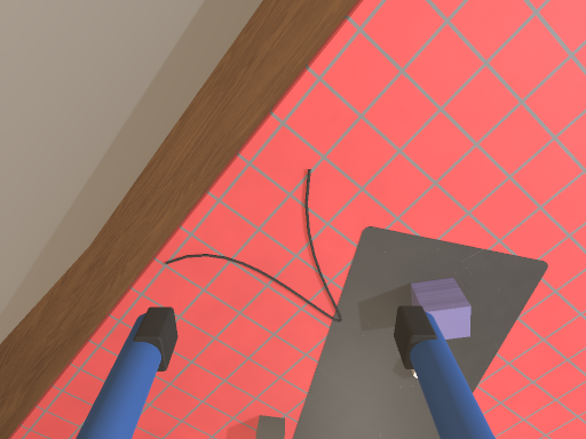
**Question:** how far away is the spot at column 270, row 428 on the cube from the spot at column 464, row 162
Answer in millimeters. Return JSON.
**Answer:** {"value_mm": 449}

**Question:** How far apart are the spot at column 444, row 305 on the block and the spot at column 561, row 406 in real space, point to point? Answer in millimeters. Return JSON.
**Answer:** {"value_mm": 321}

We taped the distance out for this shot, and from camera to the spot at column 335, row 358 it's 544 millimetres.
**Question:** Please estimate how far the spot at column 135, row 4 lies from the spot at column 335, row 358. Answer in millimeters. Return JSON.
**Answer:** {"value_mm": 464}

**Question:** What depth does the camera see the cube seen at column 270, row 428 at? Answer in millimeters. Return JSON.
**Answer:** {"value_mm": 580}

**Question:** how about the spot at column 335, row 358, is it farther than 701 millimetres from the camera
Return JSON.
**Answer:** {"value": false}

